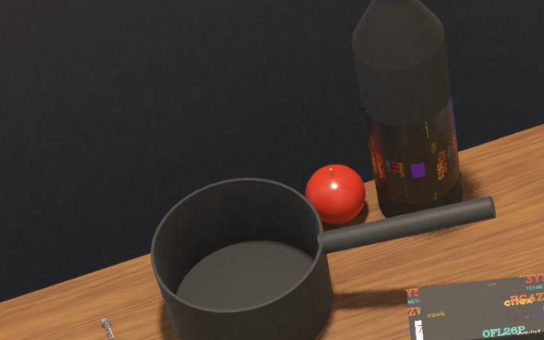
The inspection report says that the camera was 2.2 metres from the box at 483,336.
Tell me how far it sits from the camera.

2.2 metres from the camera.

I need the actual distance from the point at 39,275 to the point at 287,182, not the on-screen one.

0.4 metres

